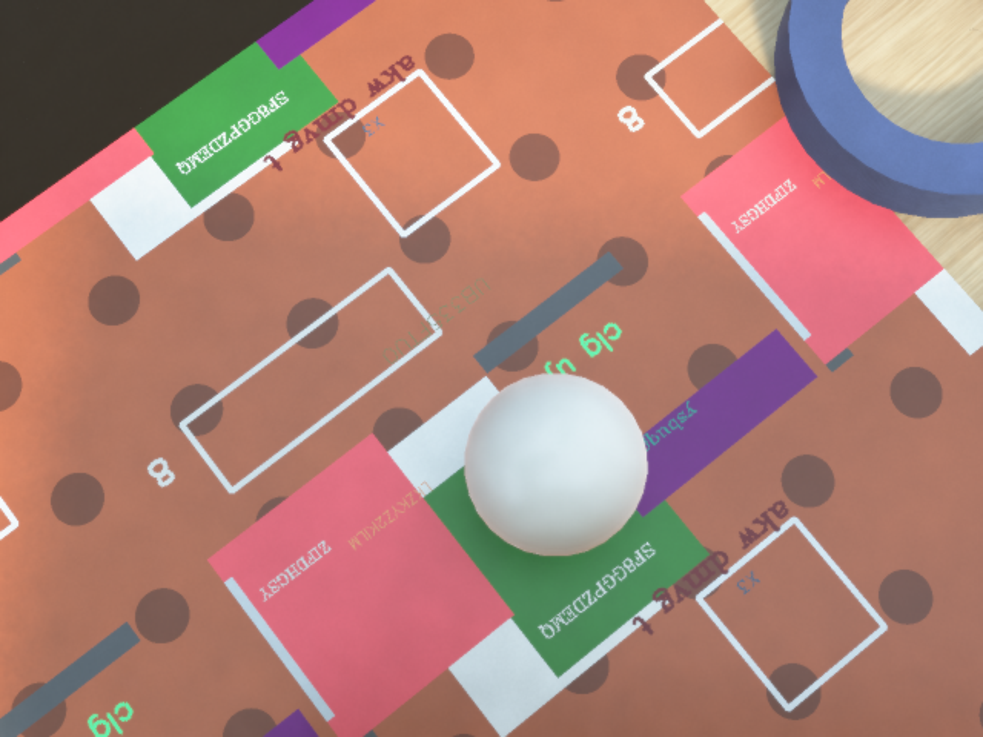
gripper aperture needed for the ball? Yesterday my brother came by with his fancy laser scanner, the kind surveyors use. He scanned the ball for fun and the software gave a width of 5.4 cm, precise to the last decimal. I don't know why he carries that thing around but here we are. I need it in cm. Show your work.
Actual span ~ 5.4 cm, as given
There's nothing to calculate: the width is 5.4 cm.
